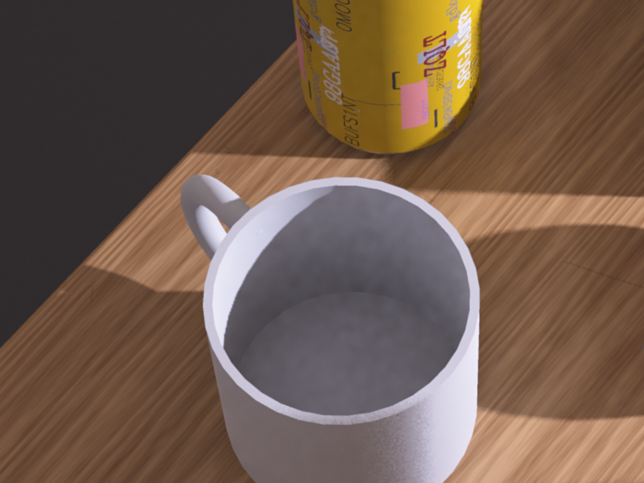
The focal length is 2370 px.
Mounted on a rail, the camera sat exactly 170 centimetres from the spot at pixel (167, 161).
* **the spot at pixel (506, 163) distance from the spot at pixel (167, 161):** 84 centimetres
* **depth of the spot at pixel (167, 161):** 170 centimetres
